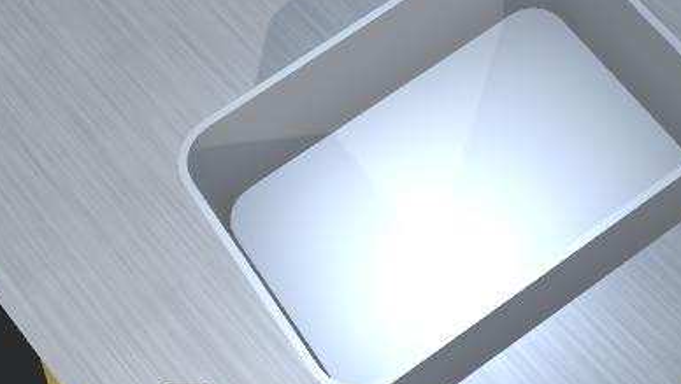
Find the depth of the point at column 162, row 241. 50.9 cm
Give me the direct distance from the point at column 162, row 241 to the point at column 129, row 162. 5.1 cm
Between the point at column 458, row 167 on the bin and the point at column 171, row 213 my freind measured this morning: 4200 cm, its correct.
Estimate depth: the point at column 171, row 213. 51.5 cm
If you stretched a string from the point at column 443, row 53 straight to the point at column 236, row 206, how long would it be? 13.4 cm
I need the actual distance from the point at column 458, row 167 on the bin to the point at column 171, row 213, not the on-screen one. I think there's been a mix-up: it looks like 15 cm, not 4200 cm.
